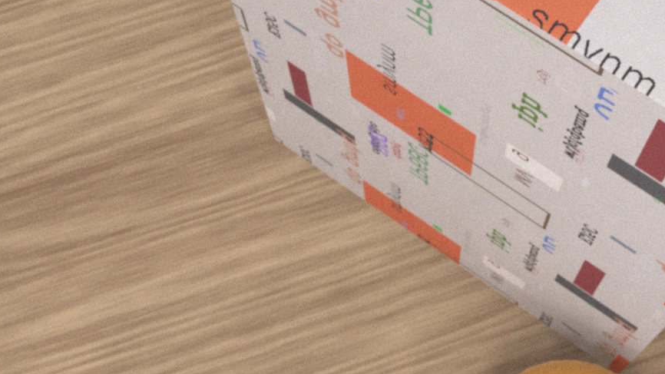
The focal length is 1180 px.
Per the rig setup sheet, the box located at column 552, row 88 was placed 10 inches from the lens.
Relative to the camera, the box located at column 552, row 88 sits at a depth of 10 inches.
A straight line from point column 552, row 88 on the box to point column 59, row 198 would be 10 inches long.
